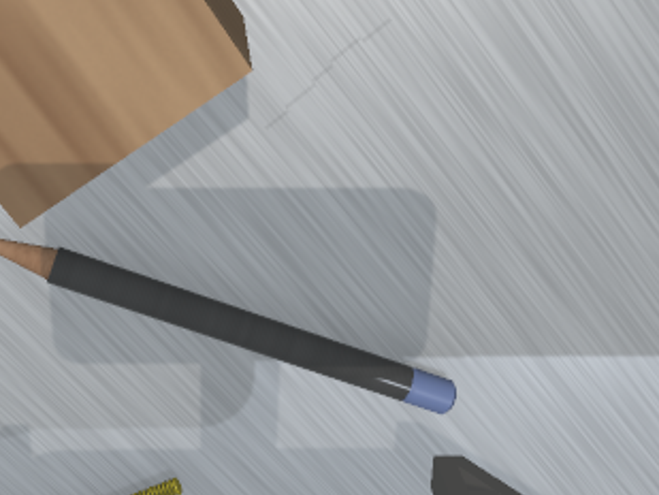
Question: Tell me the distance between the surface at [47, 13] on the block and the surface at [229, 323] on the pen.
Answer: I get 78 mm.

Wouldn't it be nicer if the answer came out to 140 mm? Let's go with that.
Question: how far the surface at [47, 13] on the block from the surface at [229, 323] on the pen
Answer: Looks like 78 mm.

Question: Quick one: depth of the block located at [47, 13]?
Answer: That's 121 mm.

